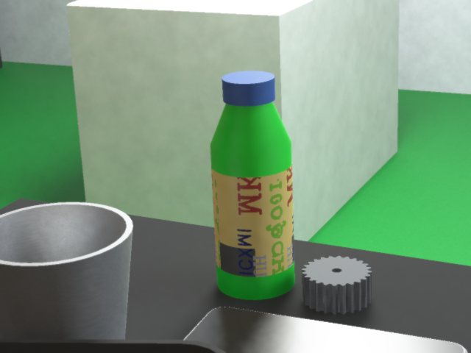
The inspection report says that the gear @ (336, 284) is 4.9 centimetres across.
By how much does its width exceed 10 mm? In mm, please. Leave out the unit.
39
